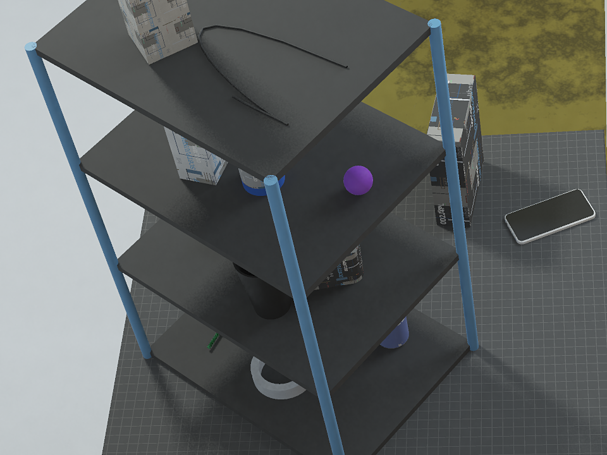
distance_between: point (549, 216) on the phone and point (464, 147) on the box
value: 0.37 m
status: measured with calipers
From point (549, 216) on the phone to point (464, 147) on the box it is 0.37 m.
